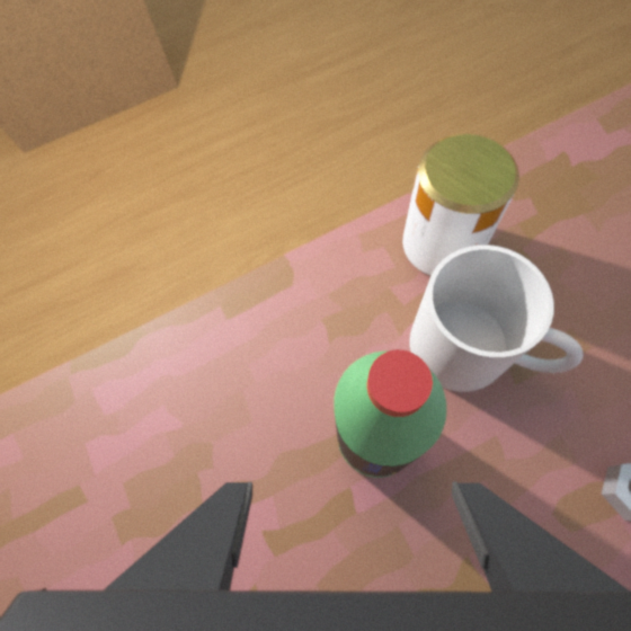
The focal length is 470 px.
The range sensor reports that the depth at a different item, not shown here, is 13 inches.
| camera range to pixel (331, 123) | 66.1 inches |
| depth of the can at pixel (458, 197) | 13.4 inches |
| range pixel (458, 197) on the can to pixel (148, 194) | 58 inches |
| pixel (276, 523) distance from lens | 14.4 inches |
